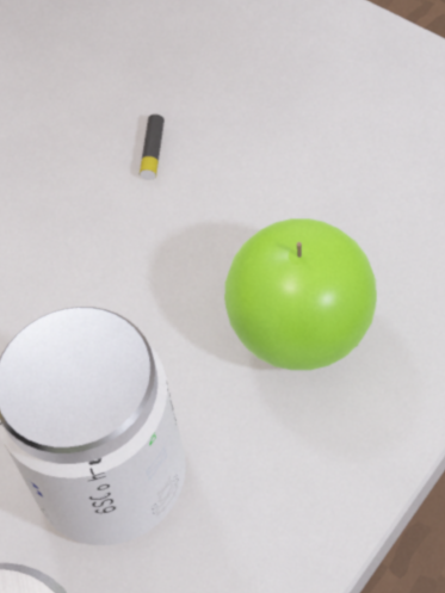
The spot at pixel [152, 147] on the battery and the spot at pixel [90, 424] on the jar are 246 millimetres apart.
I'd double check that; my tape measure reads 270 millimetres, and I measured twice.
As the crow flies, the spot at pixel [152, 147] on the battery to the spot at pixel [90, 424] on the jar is 270 millimetres.
